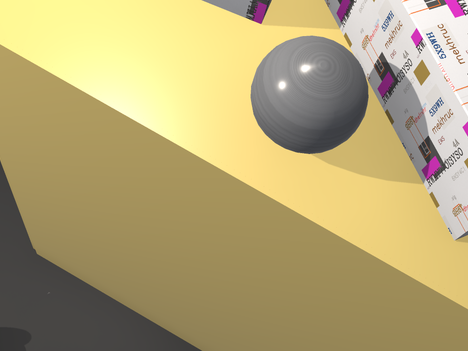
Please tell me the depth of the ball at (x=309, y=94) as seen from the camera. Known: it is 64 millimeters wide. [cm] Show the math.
Physical size ≈ 6.4 cm (your figure)
Edge pixels: (254, 76), (364, 113)
Size in pixels = √((364 − 254)² + (113 − 76)²) = 116 px
Focal length ≈ 740 px
Depth = focal length × physical size / size in pixels = 740 × 6.4 / 116 = 40.8 cm
